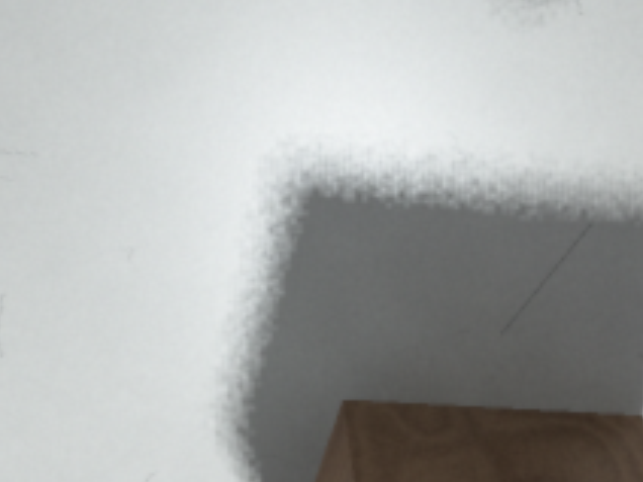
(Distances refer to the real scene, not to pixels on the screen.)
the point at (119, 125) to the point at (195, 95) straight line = 1.2 centimetres.
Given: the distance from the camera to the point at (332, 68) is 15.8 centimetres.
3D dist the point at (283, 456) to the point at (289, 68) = 8.9 centimetres.
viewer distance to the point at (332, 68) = 15.8 centimetres.
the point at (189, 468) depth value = 21.8 centimetres.
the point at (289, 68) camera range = 15.7 centimetres.
